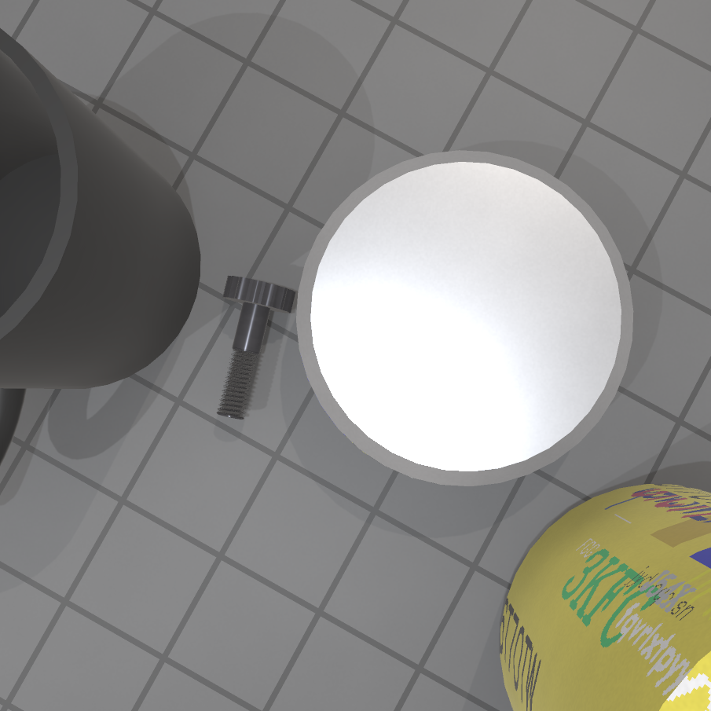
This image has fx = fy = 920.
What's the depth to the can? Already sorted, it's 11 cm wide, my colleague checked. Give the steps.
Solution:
Physical size ≈ 11.0 cm (as stated)
Opposite edges: (315, 393), (613, 243)
Size in pixels = √((613 − 315)² + (393 − 243)²) = 334 px
Depth = focal length × physical size ÷ size in pixels = 920 × 11.0 ÷ 334 = 30.3 cm
